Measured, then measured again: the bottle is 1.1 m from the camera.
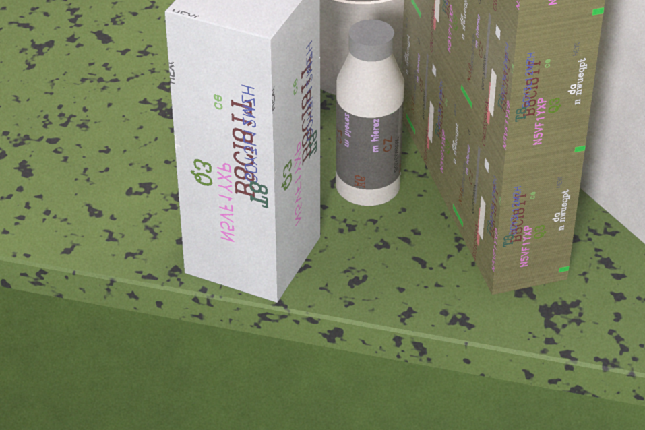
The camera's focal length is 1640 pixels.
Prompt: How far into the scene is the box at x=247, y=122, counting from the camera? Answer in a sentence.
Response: Seen from the camera, the box at x=247, y=122 lies at a depth of 0.99 m.

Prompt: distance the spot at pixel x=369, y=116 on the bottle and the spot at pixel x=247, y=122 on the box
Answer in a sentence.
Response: Measured in 3D, the distance from the spot at pixel x=369, y=116 on the bottle to the spot at pixel x=247, y=122 on the box is 0.14 m.

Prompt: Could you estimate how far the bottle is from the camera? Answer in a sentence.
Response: Relative to the camera, the bottle sits at a depth of 1.1 m.

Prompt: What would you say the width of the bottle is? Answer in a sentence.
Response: The physical width of the bottle comes out to 0.04 m.

